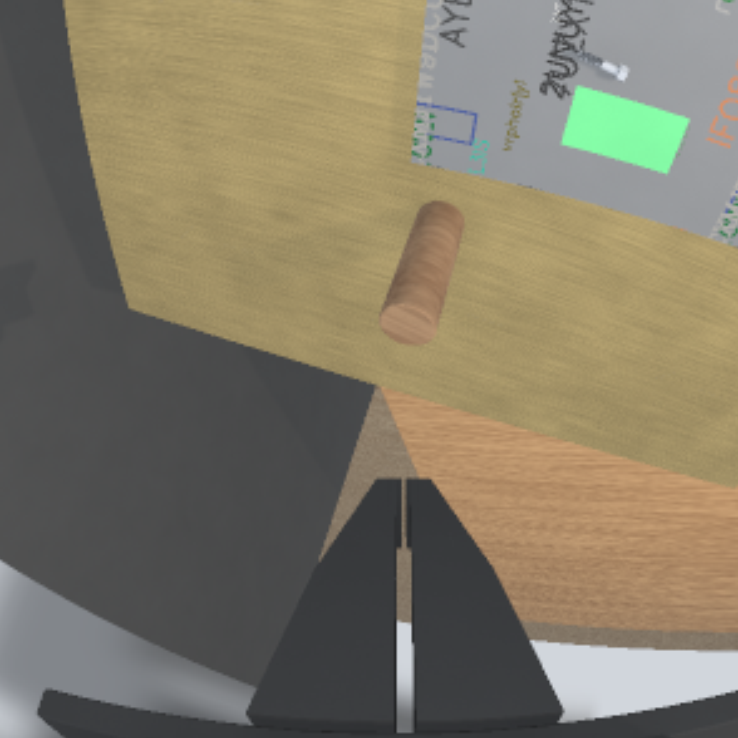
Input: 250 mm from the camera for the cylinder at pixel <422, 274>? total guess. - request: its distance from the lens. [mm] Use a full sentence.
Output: Along the camera's viewing axis, the cylinder at pixel <422, 274> is 244 mm out.
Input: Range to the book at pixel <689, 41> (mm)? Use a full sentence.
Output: The book at pixel <689, 41> sits 167 mm from the camera.
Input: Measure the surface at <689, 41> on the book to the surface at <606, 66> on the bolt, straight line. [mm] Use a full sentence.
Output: The Euclidean distance from the surface at <689, 41> on the book to the surface at <606, 66> on the bolt measures 36 mm.
